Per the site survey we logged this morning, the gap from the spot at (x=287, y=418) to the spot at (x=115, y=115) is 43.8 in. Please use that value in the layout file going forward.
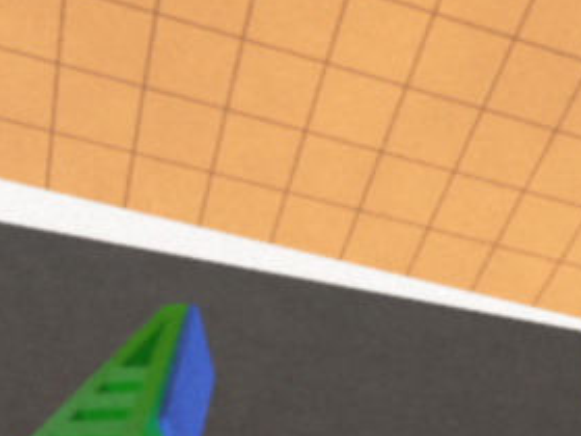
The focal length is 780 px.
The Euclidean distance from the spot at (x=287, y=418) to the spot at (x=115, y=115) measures 43.8 in.
